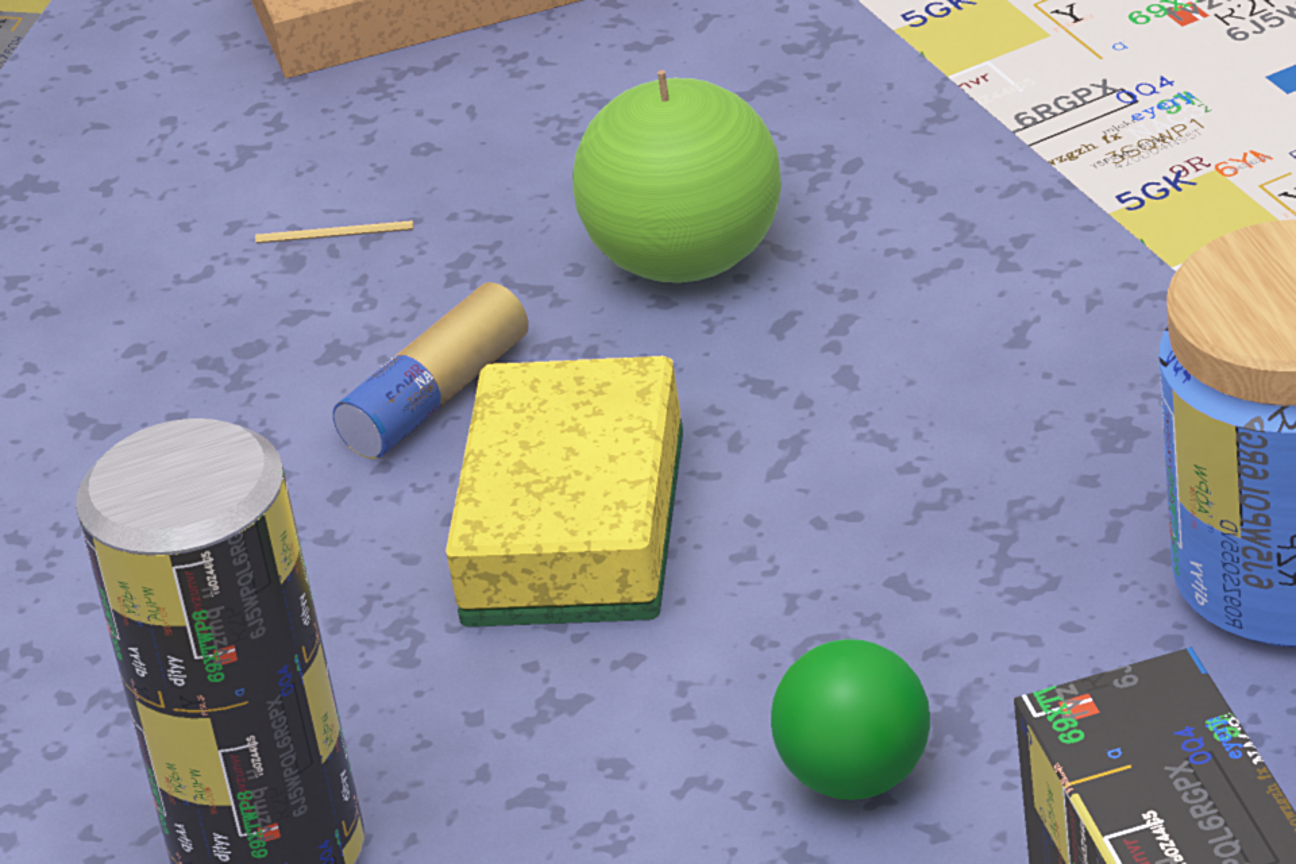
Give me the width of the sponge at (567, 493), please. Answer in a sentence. It measures about 0.066 m.
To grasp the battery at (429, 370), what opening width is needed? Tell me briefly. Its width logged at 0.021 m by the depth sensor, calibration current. 0.021 m wide.
